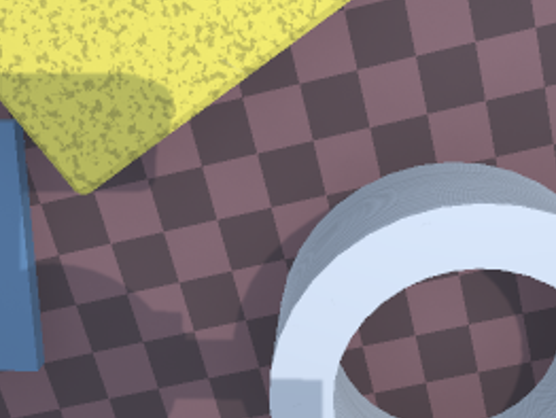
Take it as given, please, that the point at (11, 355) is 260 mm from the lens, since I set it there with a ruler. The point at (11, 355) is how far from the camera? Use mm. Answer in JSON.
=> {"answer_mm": 260}
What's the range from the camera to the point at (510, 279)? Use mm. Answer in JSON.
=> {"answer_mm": 248}
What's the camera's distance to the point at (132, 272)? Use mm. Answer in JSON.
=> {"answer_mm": 256}
